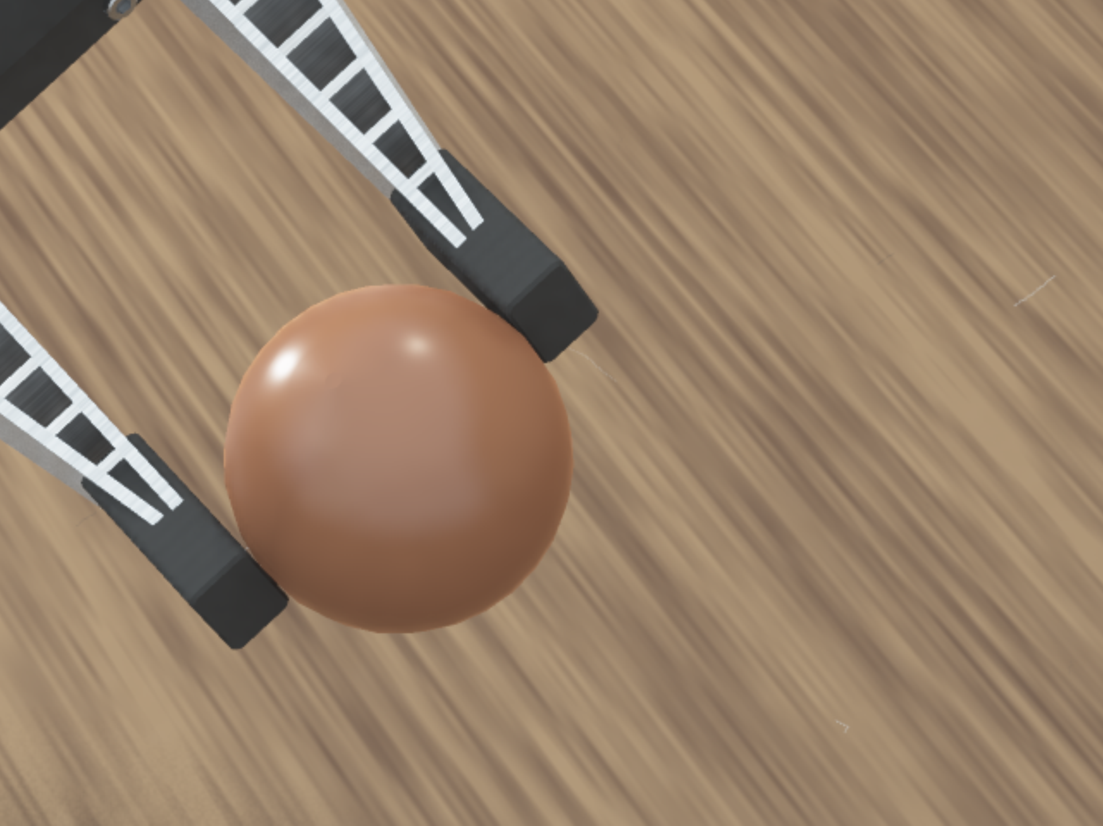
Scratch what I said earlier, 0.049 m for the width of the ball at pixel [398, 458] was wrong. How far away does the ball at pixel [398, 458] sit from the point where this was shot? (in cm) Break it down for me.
Real size ≈ 4.2 cm
Opposite edges: (241, 380), (552, 536)
Size in pixels = √((552 − 241)² + (536 − 380)²) = 348 px
Focal length ≈ 5370 px
Distance = focal length × real size / size in pixels = 5370 × 4.2 / 348 = 64.8 cm
